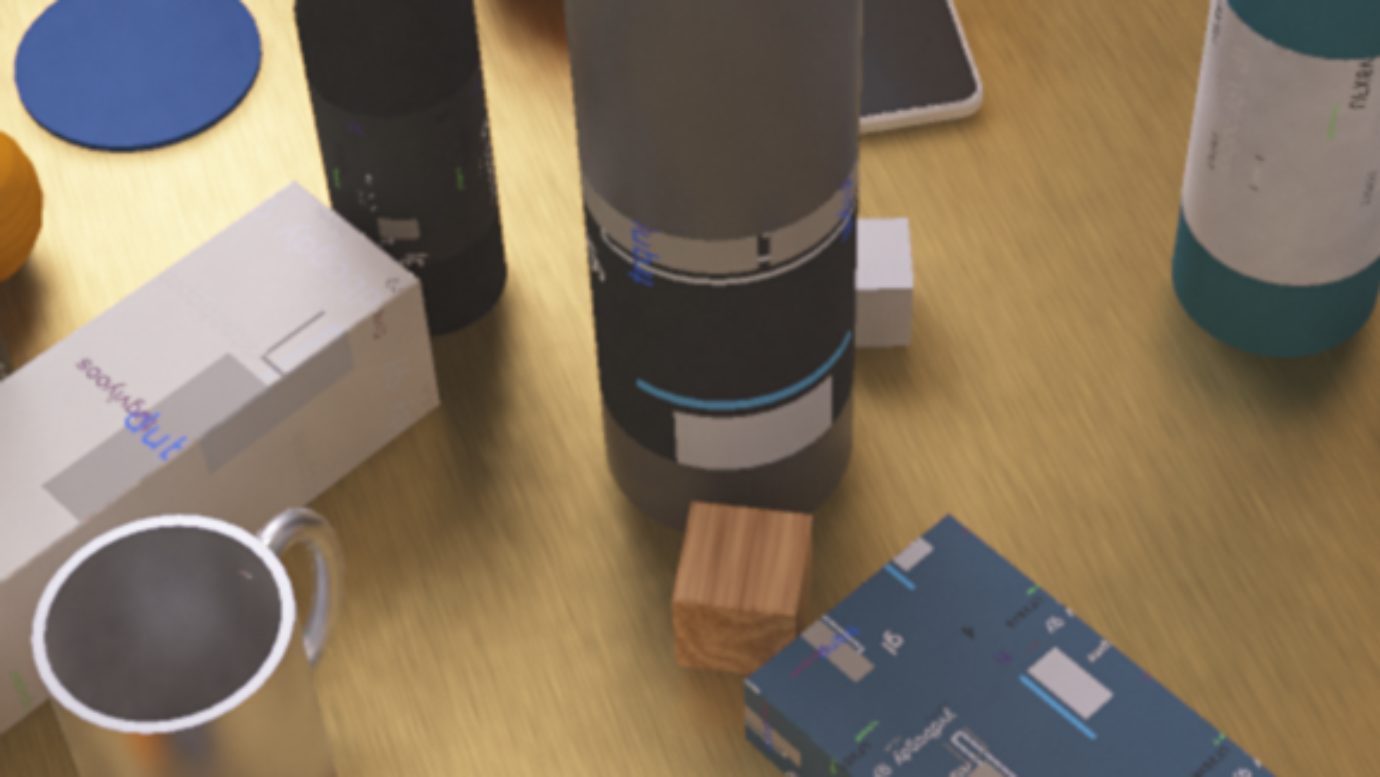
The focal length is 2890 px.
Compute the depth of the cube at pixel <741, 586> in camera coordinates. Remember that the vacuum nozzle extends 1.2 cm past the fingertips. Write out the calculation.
Physical span ~ 4.3 cm
Edge pixels: (677, 582), (808, 597)
Span in the image = sqrt((808 - 677)**2 + (597 - 582)**2) = 132 px
Distance from the camera = focal length * physical span / span in the image = 2890 * 4.3 / 132 = 94.1 cm
